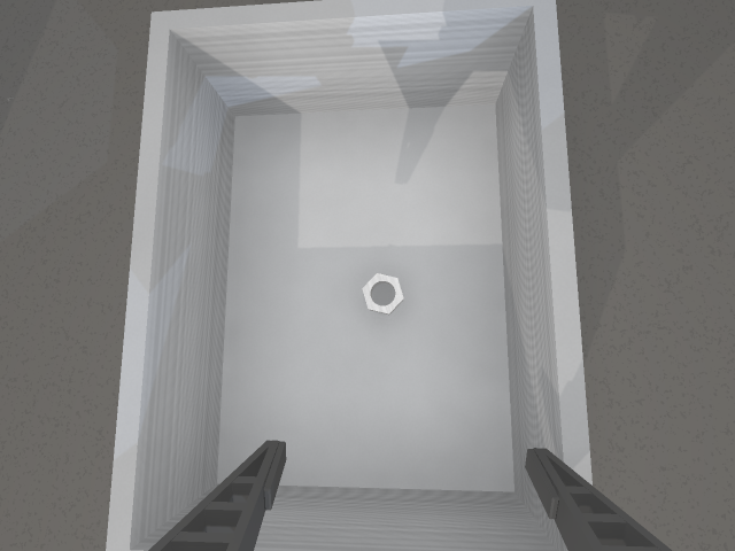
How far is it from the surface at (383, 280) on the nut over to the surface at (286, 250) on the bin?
5cm.

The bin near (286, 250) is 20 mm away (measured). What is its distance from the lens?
It looks closer to 20cm, so I'd double-check that 20 mm.

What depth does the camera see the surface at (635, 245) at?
19cm.

